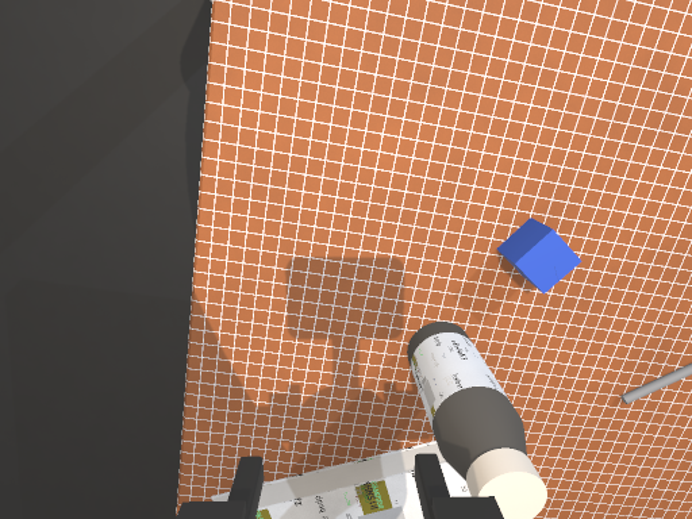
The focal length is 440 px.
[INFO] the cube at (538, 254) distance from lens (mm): 246
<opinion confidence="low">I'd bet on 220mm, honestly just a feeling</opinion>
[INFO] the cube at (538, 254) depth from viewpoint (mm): 246
